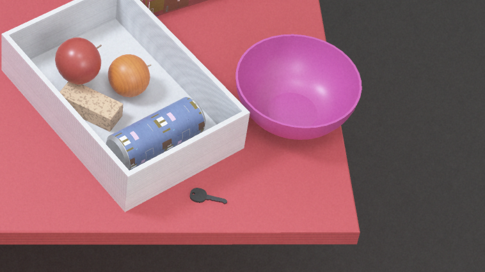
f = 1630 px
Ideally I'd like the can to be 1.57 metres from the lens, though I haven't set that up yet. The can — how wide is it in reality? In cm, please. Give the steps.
Distance from the camera ≈ 217.4 cm
Edge pixels: (148, 115), (166, 150)
Size in pixels = sqrt((166 - 148)^2 + (150 - 115)^2) = 39 px
Real size = distance from the camera * size in pixels / focal length = 217.4 * 39 / 1630 = 5.2 cm
